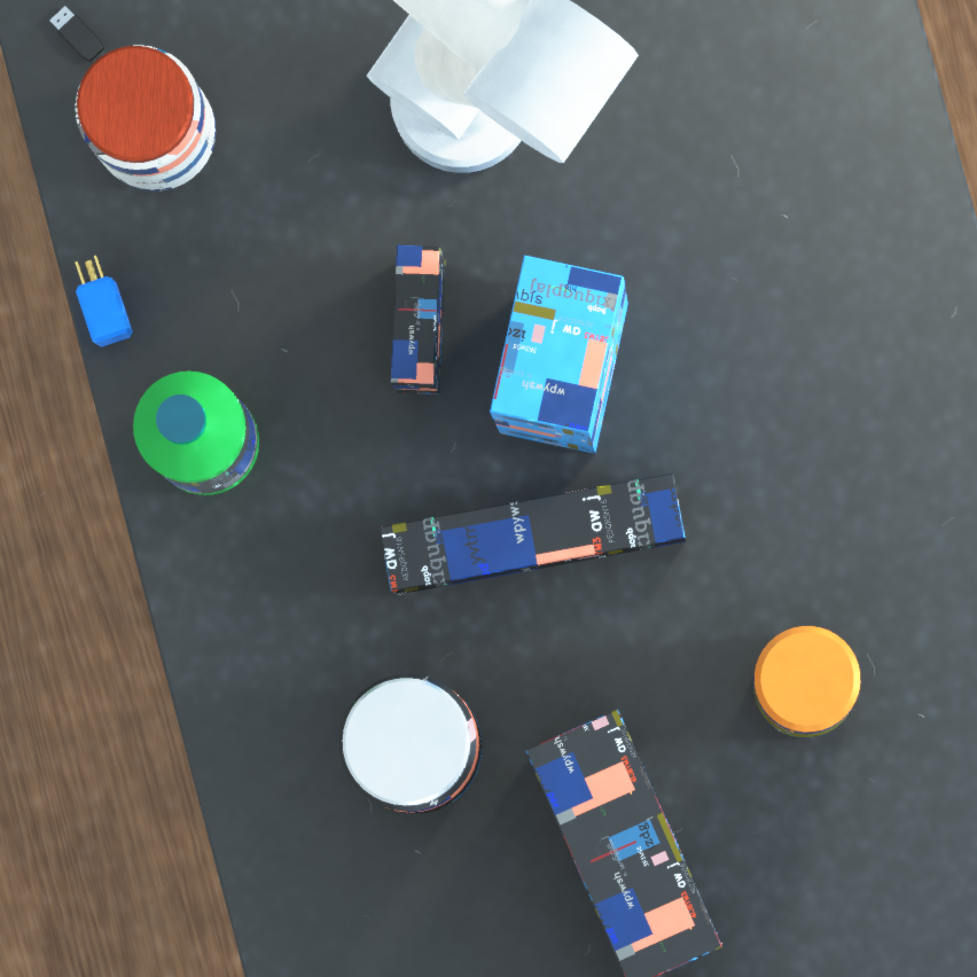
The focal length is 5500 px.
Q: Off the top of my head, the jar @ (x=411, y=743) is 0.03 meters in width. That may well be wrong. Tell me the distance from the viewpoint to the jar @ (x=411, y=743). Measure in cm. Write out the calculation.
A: Physical size: about 9.0 cm
Endpoints: (359, 694), (460, 794)
Size in pixels = sqrt((460 - 359)^2 + (794 - 694)^2) = 142 px
Distance = focal length * physical size / size in pixels = 5500 * 9.0 / 142 = 348.6 cm
